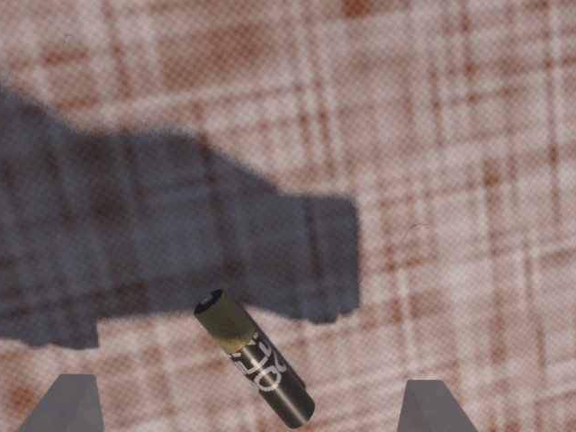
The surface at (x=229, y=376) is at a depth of 12 centimeters.
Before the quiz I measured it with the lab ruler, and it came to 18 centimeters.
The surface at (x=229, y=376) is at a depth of 18 centimeters.
